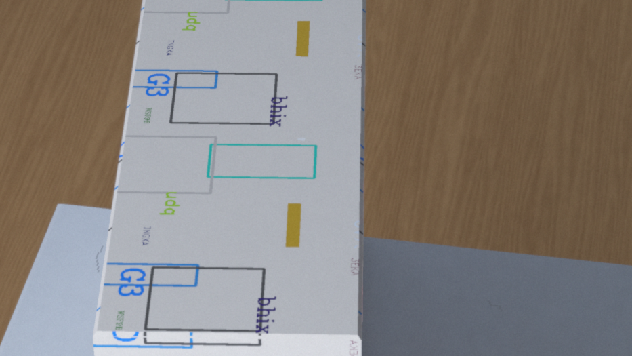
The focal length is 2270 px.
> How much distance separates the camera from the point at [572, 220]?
Around 2009 mm
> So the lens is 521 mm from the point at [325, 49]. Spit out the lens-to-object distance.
521 mm
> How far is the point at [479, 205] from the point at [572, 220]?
Around 84 mm
